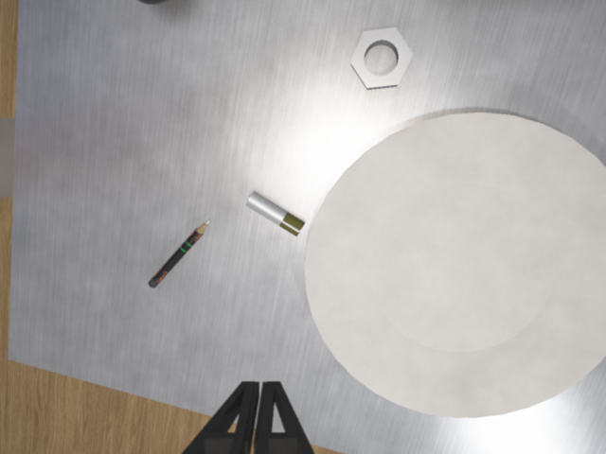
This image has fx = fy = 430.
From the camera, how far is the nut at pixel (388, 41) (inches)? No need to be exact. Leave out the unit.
12

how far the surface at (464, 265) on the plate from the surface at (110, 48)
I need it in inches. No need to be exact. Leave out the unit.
13

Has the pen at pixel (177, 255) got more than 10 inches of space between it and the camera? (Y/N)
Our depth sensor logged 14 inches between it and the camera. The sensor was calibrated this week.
Y

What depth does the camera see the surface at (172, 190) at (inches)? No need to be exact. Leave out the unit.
14

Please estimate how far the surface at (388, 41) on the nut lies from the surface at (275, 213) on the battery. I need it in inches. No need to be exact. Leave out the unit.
6

